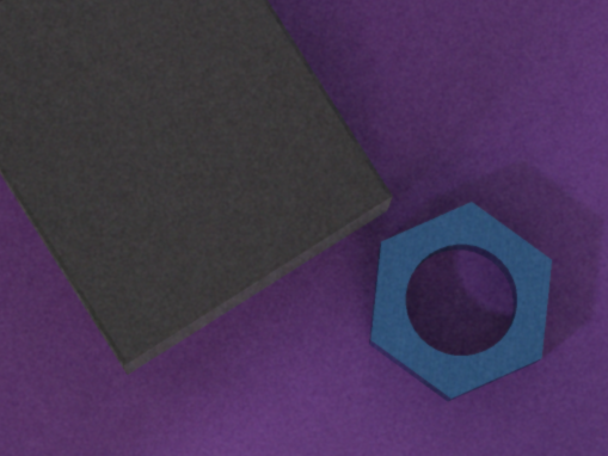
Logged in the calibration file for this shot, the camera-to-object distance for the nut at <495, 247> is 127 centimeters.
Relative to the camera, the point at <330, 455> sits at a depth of 128.6 centimeters.
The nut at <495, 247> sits 127 centimeters from the camera.
